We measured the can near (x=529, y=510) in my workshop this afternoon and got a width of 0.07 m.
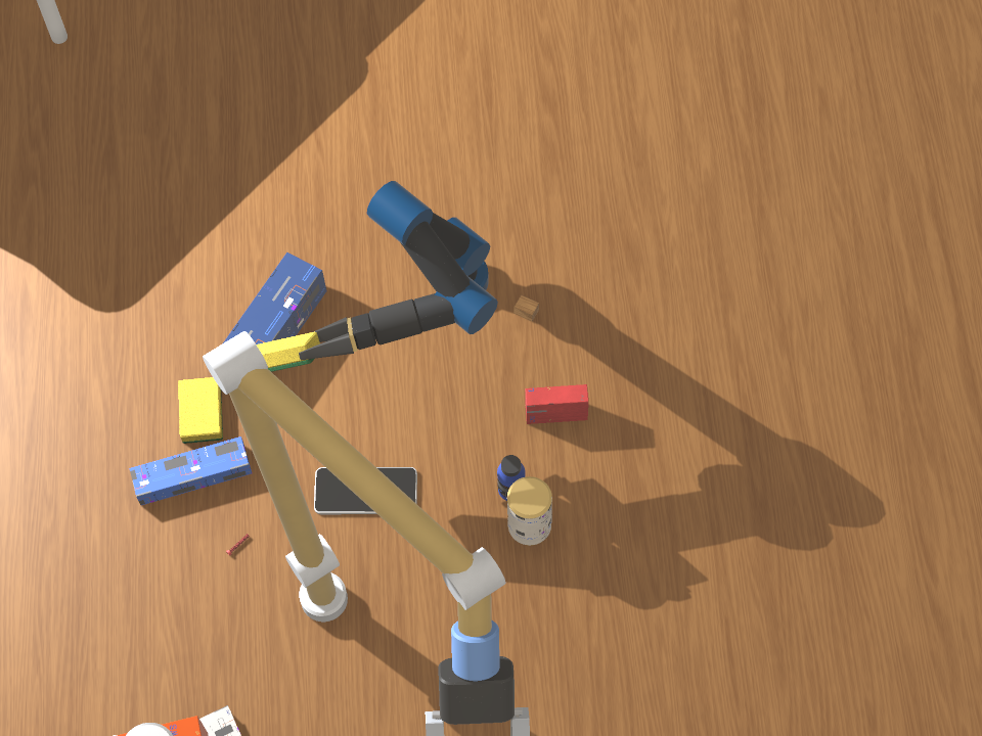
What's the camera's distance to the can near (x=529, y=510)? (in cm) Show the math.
True span = 7.0 cm (from the question)
Edges: (507, 511), (551, 511)
Span in the image = 551 − 507 = 44 px
Focal length ≈ 1950 px
Depth = focal length × true span ÷ span in the image = 1950 × 7.0 ÷ 44 = 310.2 cm
